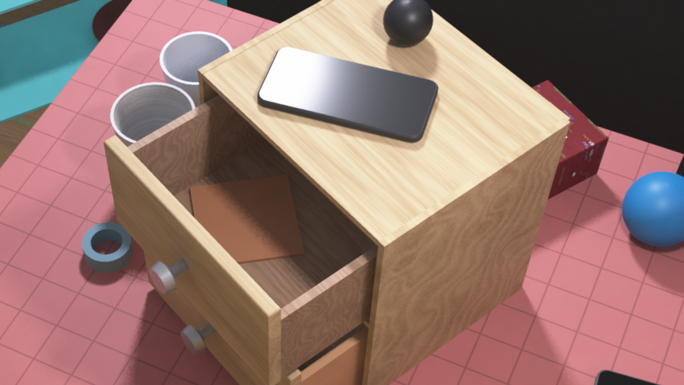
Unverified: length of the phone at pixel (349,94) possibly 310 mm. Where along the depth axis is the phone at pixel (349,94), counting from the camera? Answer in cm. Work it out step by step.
Real size ~ 14.2 cm
Opposite edges: (266, 74), (430, 113)
Size in pixels = sqrt((430 - 266)**2 + (113 - 74)**2) = 169 px
Focal length ~ 1200 px
Depth = focal length * real size / size in pixels = 1200 * 14.2 / 169 = 100.8 cm
